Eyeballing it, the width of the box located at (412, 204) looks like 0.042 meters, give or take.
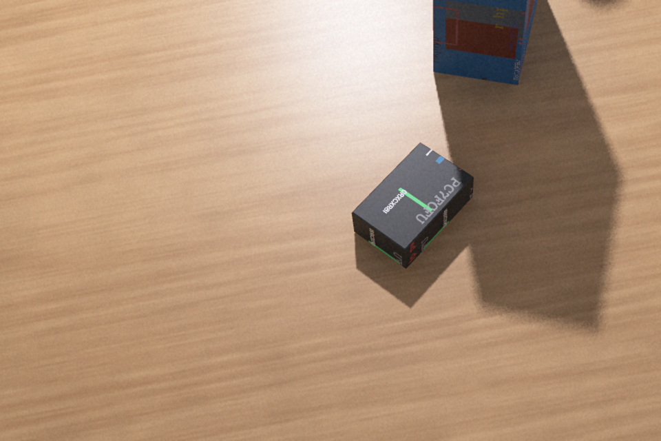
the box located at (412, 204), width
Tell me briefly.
Around 0.051 meters across.
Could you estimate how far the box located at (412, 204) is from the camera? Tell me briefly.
Somewhere near 0.687 meters.
